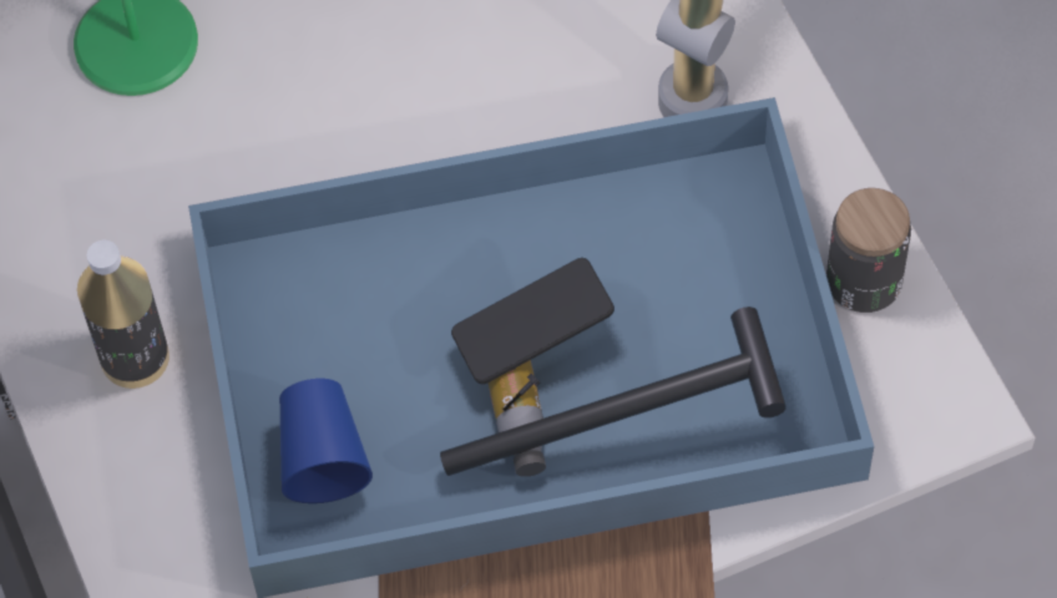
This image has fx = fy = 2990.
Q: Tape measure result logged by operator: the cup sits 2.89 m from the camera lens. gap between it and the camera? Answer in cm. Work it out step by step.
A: Depth ≈ 289.0 cm (your figure)
Answer: 289.0 cm
